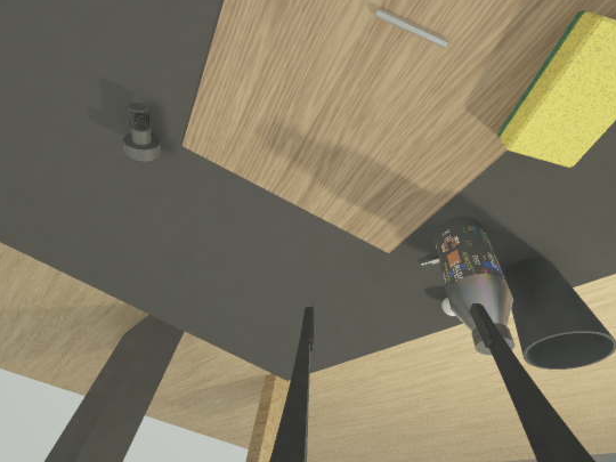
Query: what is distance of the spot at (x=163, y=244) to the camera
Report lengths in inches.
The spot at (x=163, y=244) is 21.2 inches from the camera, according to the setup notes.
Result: 21.2 inches
